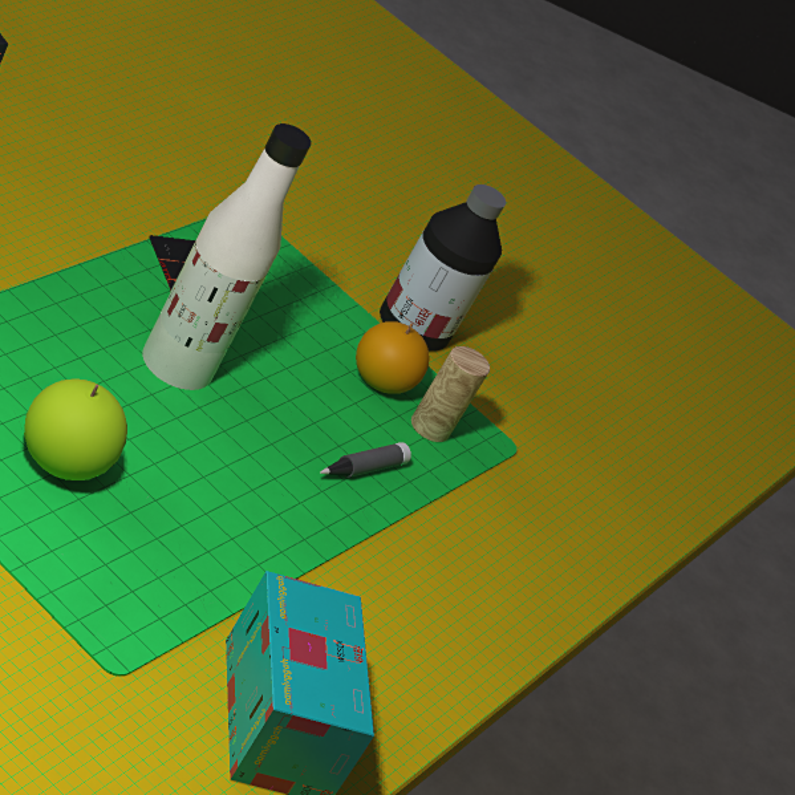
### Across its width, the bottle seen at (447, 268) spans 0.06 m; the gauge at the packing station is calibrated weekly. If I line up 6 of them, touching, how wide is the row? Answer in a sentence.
That comes to 0.36 m.

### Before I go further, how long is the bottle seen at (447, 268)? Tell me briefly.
0.13 m.

